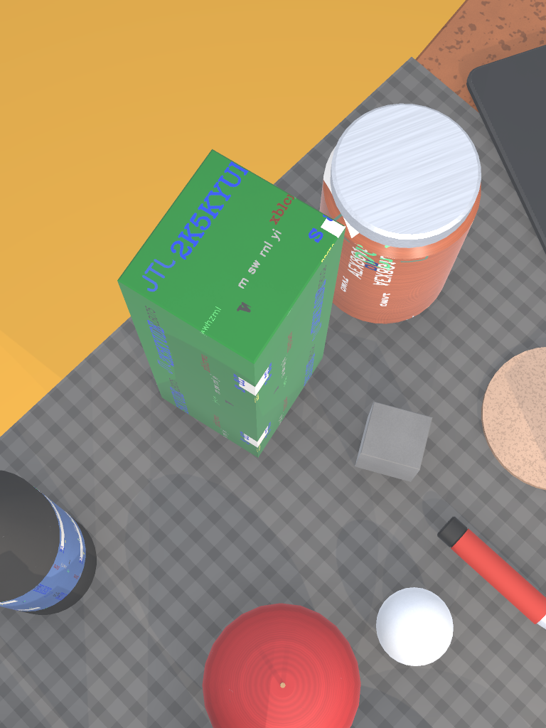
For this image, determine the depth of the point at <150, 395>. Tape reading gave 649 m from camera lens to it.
Roughly 649mm. The 649 m figure must have the wrong number or unit.
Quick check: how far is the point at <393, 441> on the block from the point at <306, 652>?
132mm
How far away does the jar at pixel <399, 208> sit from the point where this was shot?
540mm
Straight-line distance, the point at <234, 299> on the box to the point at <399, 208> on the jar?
131mm
